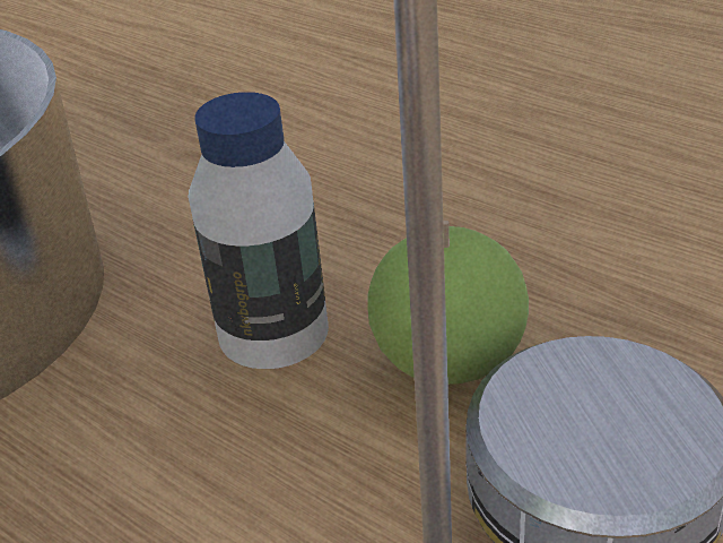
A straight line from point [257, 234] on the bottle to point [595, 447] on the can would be 13.7 centimetres long.
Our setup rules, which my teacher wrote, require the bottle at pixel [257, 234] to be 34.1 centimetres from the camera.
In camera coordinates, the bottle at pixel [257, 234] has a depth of 36.2 centimetres.
